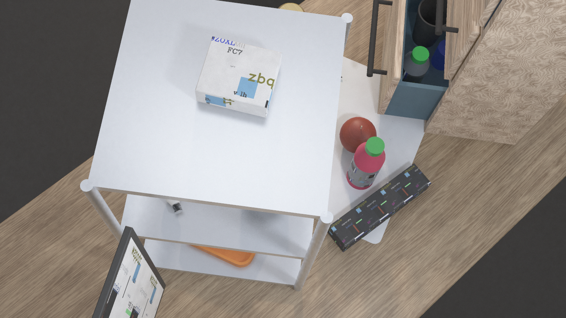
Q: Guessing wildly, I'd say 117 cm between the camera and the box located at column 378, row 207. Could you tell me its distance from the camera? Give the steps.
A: True size ≈ 19.9 cm
Endpoints: (334, 240), (423, 173)
Apparent size = √((423 − 334)² + (240 − 173)²) = 111 px
Focal length ≈ 680 px
Distance from the camera = focal length × true size / apparent size = 680 × 19.9 / 111 = 121.9 cm
